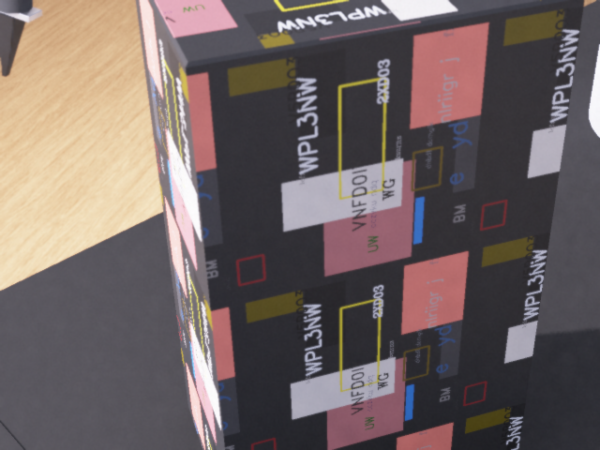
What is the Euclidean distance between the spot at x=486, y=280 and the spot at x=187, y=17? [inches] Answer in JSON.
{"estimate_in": 4}

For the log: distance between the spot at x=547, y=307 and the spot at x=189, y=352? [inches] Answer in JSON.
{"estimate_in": 6}

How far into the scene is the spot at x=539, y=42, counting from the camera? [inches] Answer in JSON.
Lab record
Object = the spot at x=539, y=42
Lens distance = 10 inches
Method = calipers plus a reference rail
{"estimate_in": 10}

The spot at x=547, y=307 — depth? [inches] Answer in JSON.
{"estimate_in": 16}

